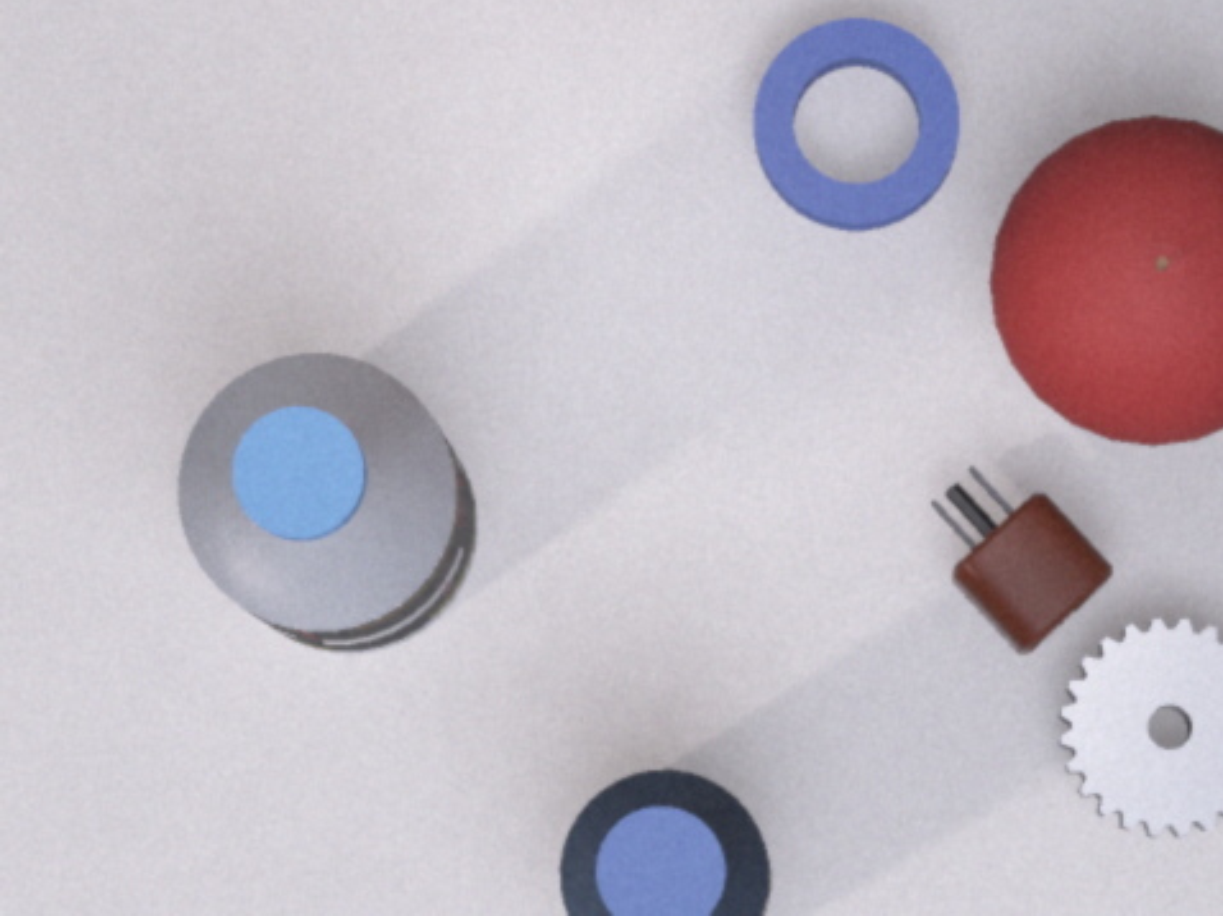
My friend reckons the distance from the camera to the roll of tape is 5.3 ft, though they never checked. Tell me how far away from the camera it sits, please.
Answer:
~6.2 ft
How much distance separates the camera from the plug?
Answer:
~6.1 ft
